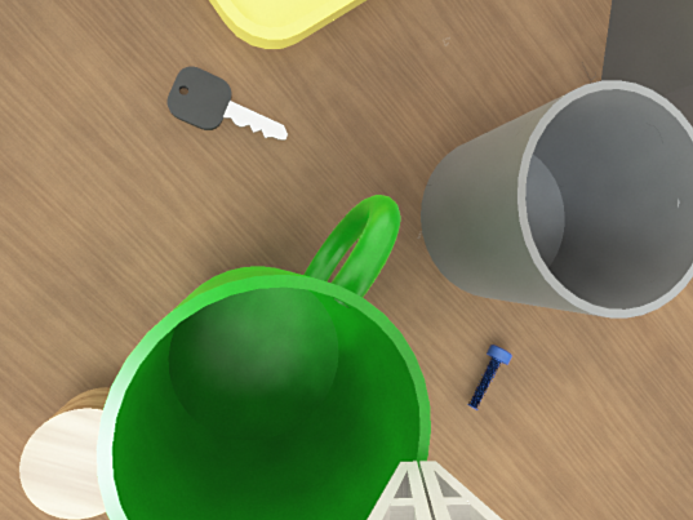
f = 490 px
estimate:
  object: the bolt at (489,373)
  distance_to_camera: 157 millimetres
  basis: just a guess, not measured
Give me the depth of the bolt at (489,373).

Approx. 235 millimetres.

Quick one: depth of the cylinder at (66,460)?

Approx. 175 millimetres.

